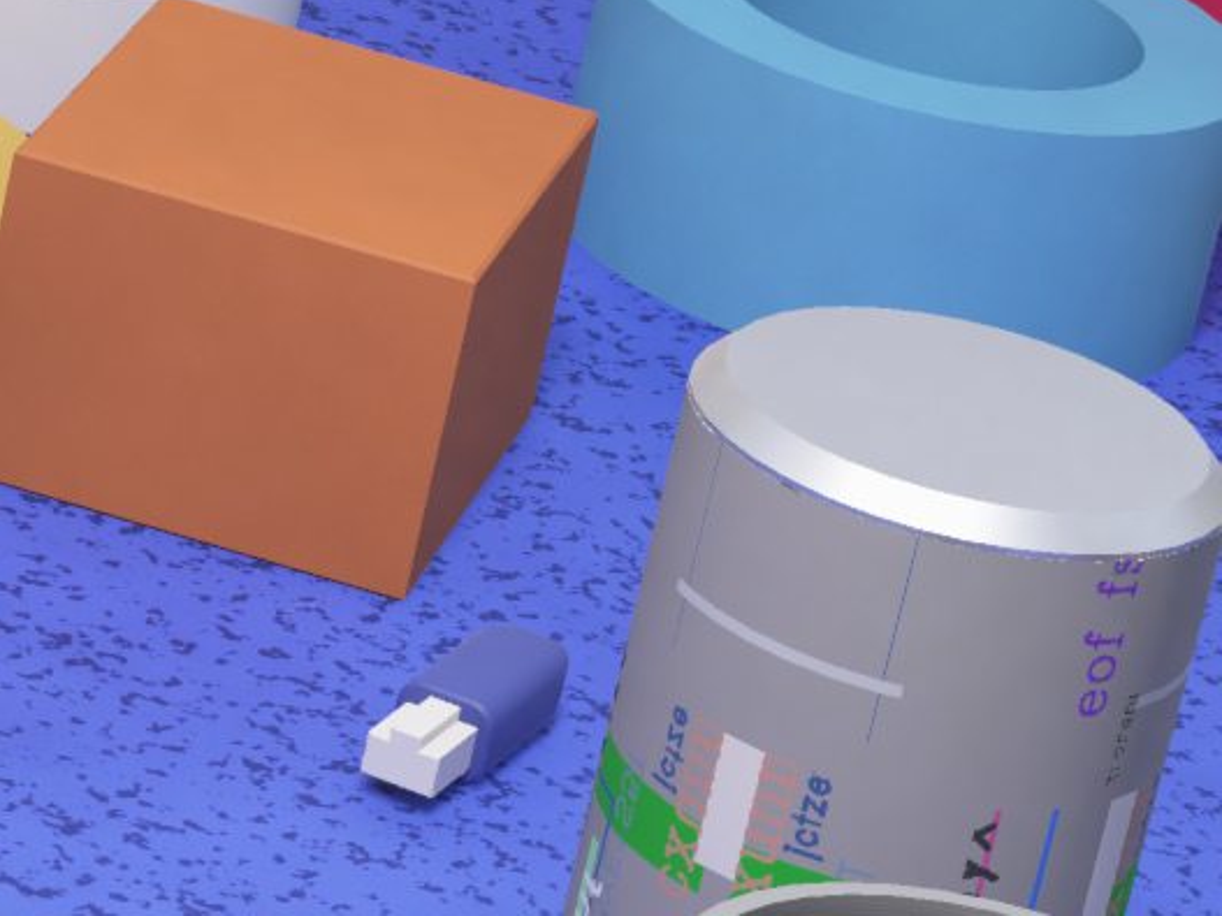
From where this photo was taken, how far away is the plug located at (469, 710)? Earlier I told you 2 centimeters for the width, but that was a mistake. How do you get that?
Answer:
Actual size ≈ 1.7 cm
Opposite edges: (429, 668), (502, 759)
Size in pixels = √((502 − 429)² + (759 − 668)²) = 117 px
Focal length ≈ 8410 px
Distance = focal length × actual size / size in pixels = 8410 × 1.7 / 117 = 122.2 cm
